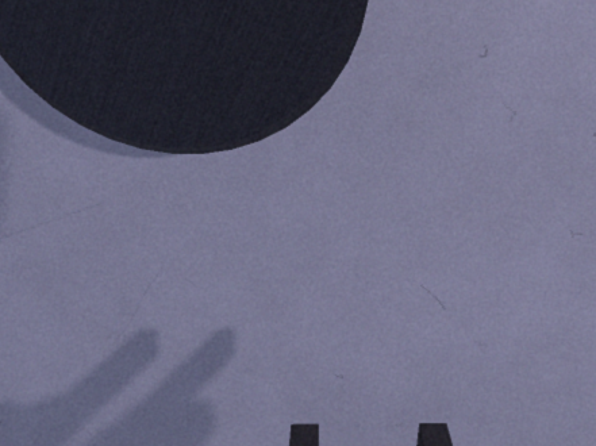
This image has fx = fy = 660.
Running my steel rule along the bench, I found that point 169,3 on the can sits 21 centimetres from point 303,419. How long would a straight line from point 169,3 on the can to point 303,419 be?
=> 21 centimetres
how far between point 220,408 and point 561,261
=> 16 centimetres
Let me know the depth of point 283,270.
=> 25.1 centimetres
